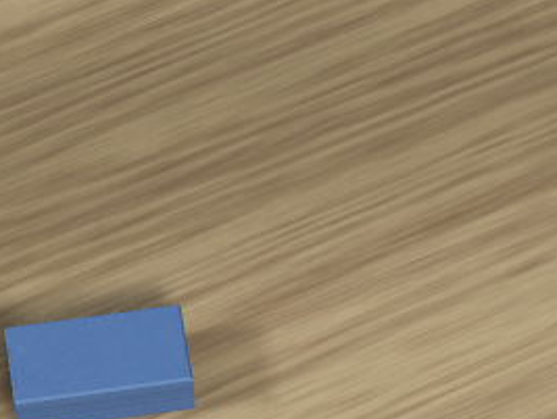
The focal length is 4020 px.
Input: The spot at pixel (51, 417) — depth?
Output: I'd say 114.9 centimeters.
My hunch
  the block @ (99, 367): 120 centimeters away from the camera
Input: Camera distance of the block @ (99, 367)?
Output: The depth is 114.8 centimeters.
